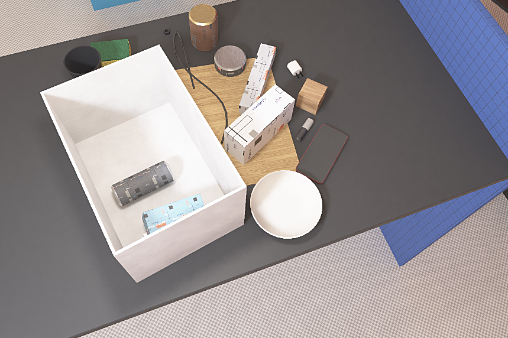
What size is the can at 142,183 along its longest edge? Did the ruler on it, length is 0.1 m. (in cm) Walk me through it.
Actual span = 10.0 cm (as stated)
There's nothing to calculate: the length is 10.0 cm.
